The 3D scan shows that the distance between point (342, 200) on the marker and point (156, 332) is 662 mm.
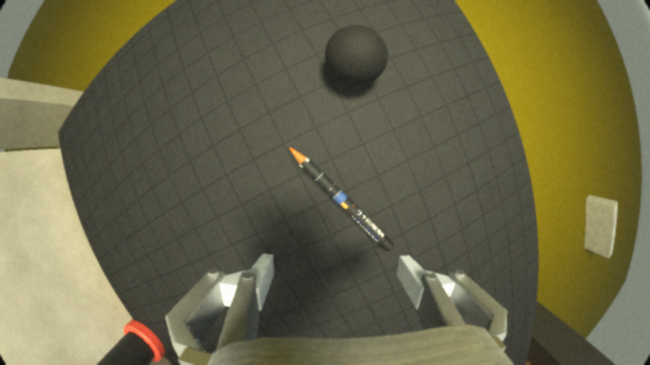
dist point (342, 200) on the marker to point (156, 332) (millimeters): 662
